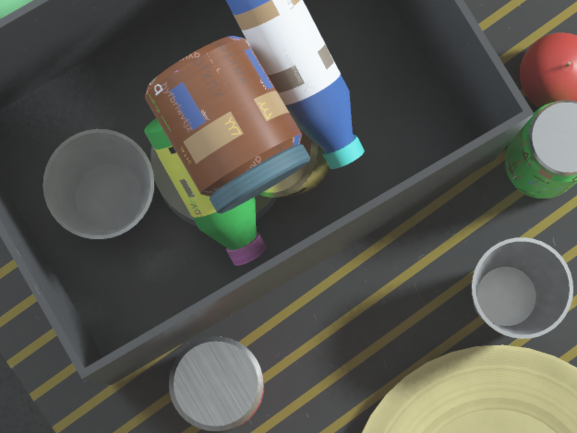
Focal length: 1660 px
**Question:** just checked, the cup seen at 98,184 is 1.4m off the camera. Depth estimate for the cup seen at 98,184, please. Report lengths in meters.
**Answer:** It's 1.4 m away.

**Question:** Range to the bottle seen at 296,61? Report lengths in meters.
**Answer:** The camera is 1.225 m from the bottle seen at 296,61.

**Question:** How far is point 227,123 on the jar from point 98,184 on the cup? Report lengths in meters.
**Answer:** It comes to 0.252 m.

